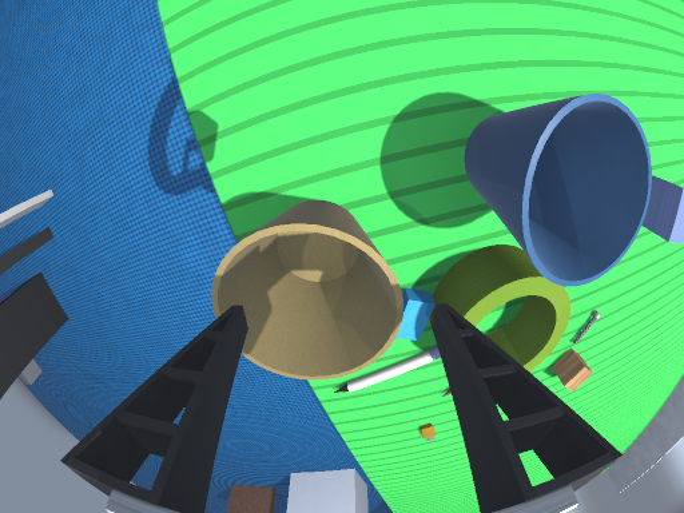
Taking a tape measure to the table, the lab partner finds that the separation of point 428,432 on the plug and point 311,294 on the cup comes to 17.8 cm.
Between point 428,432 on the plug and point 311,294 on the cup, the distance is 17.8 cm.
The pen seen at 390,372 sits 18.1 cm from the camera.
